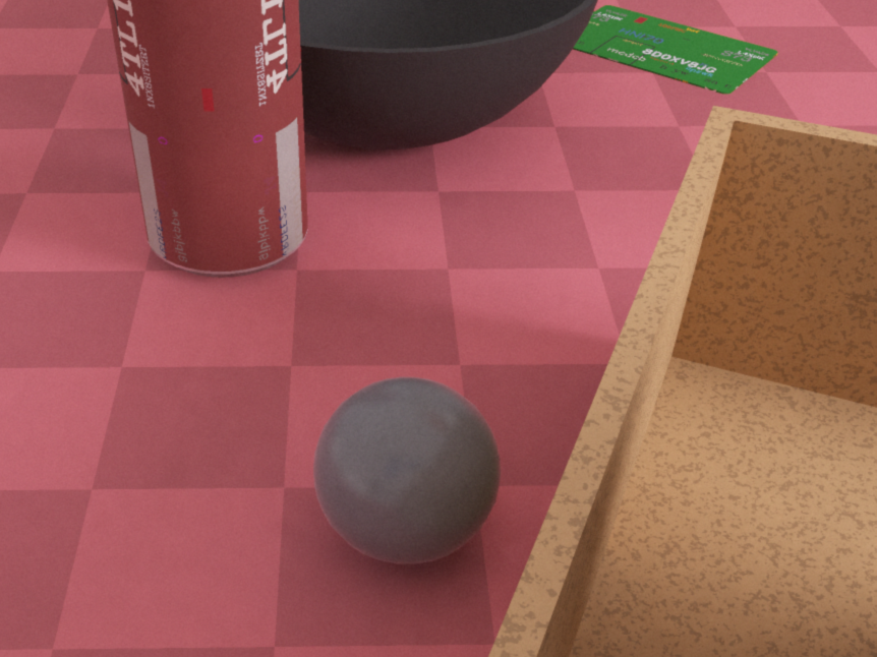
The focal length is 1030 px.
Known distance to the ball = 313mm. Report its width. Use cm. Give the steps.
Depth = 31.3 cm, as given
Endpoints: (340, 403), (472, 535)
Apparent size = √((472 − 340)² + (535 − 403)²) = 187 px
Real size = depth × apparent size / focal length = 31.3 × 187 / 1030 = 5.7 cm
